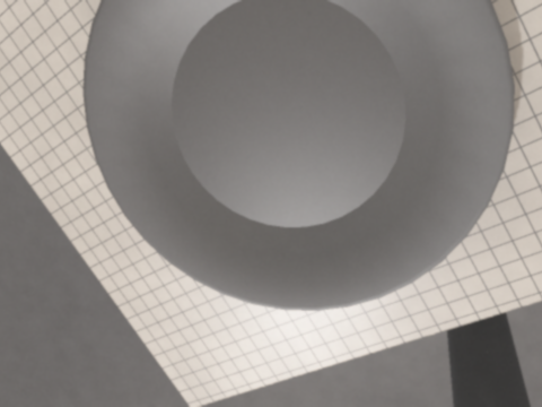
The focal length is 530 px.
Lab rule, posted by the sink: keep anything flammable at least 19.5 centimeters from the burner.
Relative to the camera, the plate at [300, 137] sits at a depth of 34.9 centimeters.
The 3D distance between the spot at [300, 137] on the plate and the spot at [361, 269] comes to 9.8 centimeters.
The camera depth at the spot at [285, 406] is 133 centimeters.
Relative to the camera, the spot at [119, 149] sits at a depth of 36.9 centimeters.
